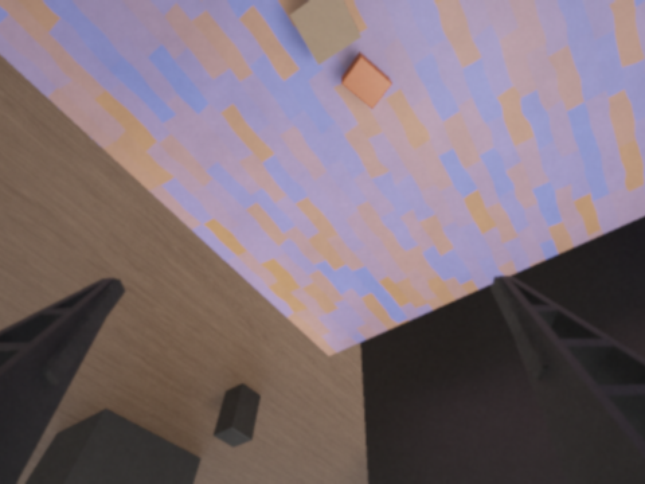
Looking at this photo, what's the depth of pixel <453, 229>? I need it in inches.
Approx. 17.6 inches
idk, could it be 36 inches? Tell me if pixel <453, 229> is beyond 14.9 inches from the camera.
Yes
